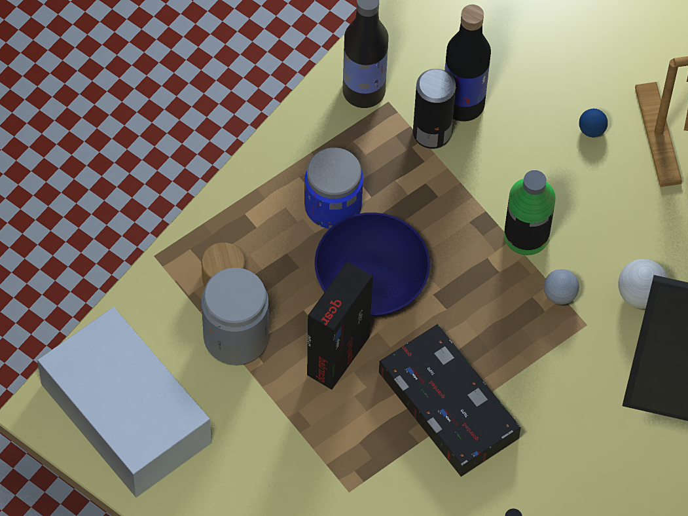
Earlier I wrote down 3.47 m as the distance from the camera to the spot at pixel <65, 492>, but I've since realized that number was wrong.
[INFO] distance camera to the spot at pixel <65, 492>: 4.56 m
